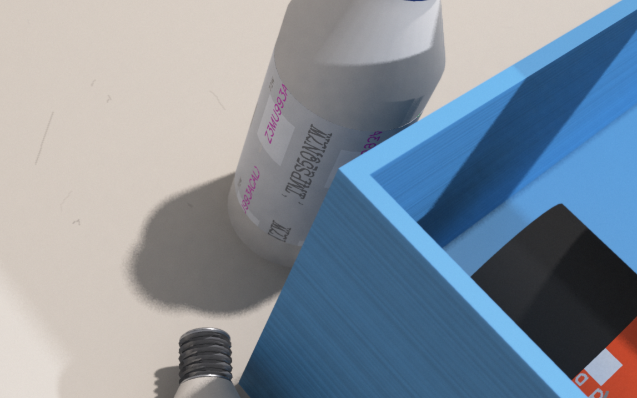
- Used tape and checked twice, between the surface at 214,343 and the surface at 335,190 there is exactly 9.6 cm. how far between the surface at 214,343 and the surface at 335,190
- 9.6 cm.
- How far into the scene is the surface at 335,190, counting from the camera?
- 20.7 cm.
